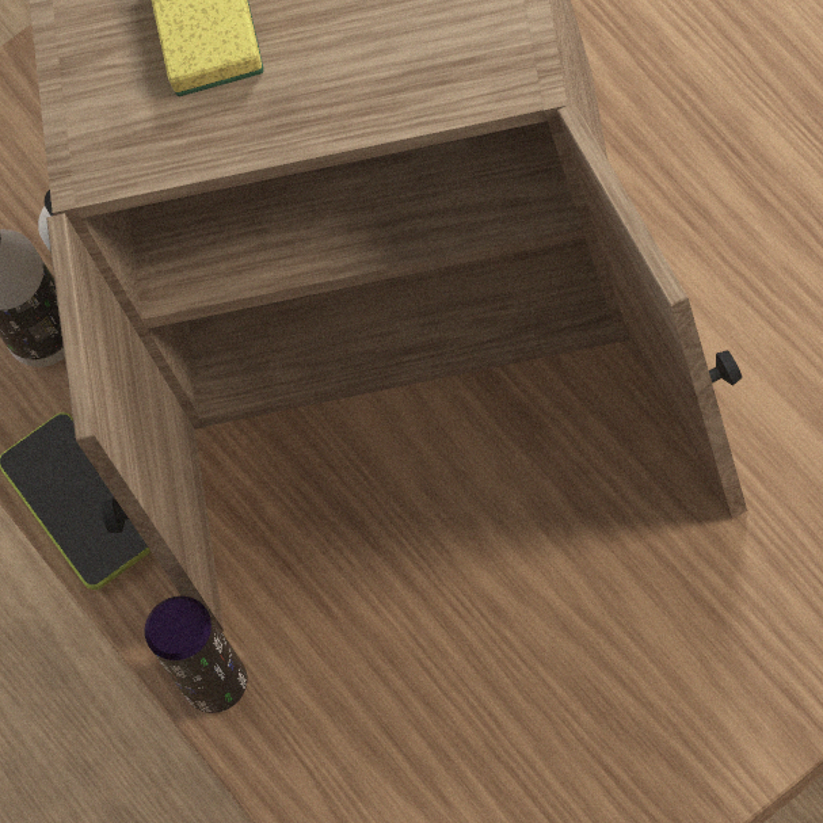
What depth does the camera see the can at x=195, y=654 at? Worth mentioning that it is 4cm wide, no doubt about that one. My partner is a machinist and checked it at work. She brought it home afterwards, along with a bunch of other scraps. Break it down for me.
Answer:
Real size = 4.0 cm, as given
Endpoints: (168, 673), (223, 636)
Size in the image = √((223 - 168)² + (673 - 636)²) = 66 px
Focal length ≈ 3810 px
Depth = focal length · real size / size in the image = 3810 · 4.0 / 66 = 230.9 cm
